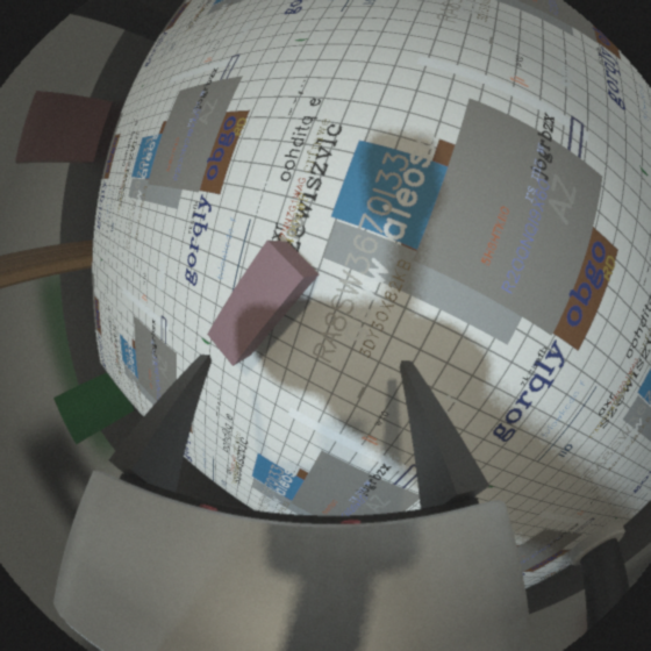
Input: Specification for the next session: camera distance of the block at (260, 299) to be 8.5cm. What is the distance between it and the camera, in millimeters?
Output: Approx. 144 mm.
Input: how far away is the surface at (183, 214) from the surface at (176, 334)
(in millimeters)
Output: Approx. 116 mm.
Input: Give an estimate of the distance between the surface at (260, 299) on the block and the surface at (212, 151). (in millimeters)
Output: Approx. 137 mm.
